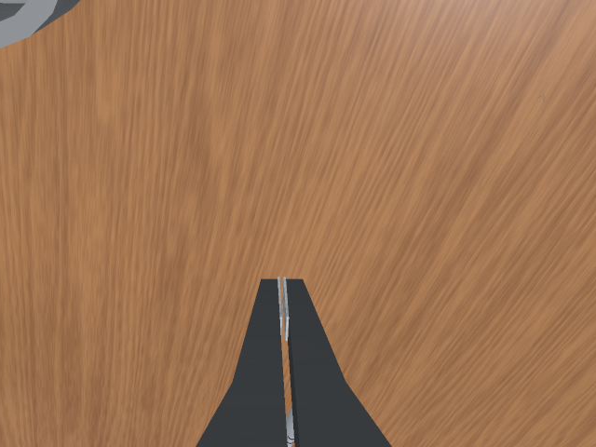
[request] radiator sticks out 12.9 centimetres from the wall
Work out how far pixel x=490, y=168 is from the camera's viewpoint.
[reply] 15.4 centimetres
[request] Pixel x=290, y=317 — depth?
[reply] 12.5 centimetres
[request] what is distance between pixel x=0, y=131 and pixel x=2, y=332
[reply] 9.8 centimetres
